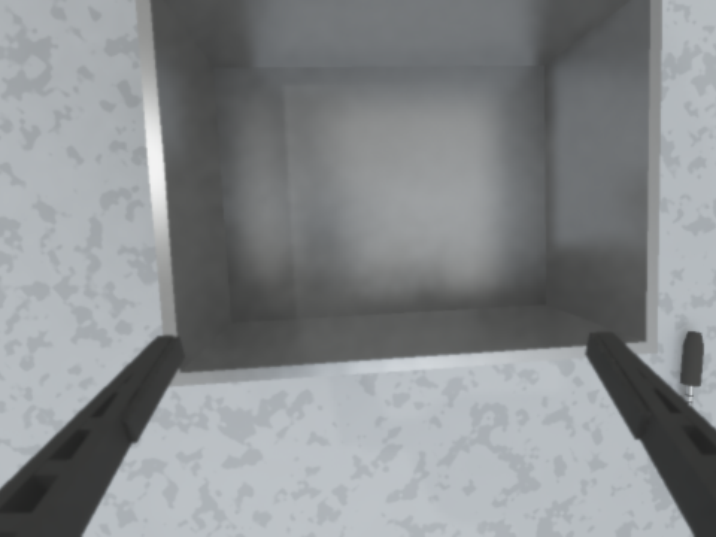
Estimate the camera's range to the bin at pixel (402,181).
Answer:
23 cm
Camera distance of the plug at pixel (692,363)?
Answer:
24.1 cm
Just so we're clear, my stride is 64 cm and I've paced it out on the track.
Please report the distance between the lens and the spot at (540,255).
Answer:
23.7 cm
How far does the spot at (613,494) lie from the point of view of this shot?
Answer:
25.4 cm
